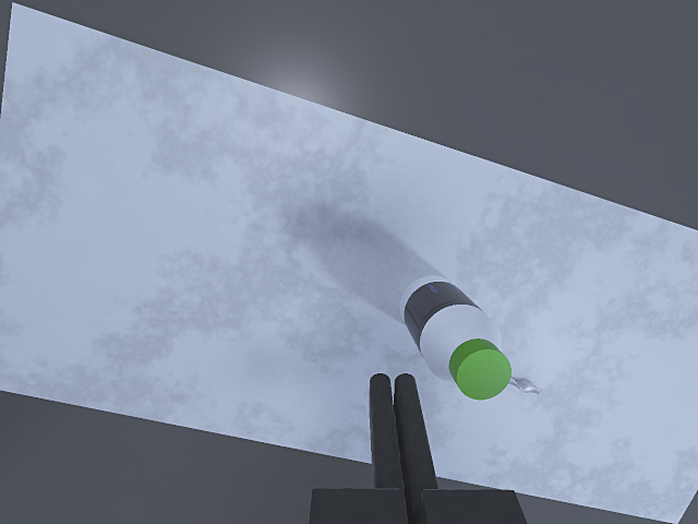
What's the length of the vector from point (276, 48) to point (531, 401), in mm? 334 millimeters
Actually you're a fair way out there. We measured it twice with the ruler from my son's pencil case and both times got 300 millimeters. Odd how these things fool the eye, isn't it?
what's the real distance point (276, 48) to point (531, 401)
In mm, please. 300 millimeters
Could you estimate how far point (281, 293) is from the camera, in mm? 276 millimeters
